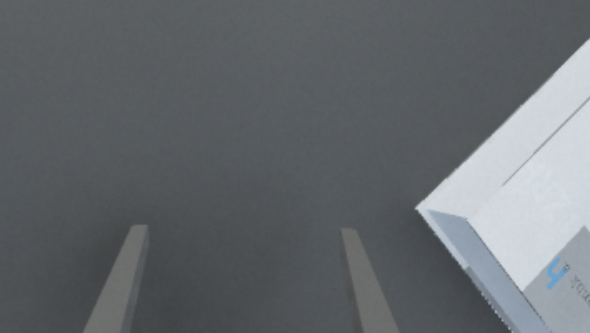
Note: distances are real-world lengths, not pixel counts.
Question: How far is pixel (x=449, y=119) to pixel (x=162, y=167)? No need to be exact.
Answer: 3 inches

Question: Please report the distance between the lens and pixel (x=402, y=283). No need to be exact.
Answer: 6 inches

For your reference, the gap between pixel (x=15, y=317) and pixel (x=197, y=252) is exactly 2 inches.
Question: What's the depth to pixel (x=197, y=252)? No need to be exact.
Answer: 6 inches

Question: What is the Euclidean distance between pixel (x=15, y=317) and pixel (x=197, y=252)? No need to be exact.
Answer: 2 inches

